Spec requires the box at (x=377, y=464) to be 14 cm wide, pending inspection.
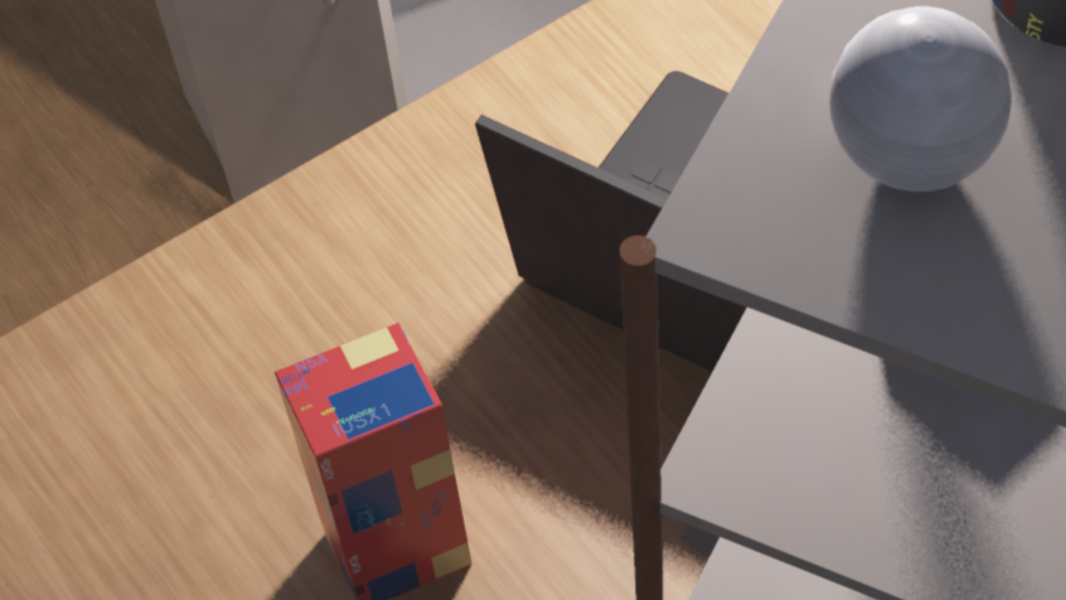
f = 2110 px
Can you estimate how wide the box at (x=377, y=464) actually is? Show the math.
Distance ≈ 122.0 cm
Opposite edges: (310, 488), (448, 445)
Span in pixels = √((448 - 310)² + (488 - 445)²) = 145 px
Physical span = distance × span in pixels / focal length = 122.0 × 145 / 2110 = 8.4 cm
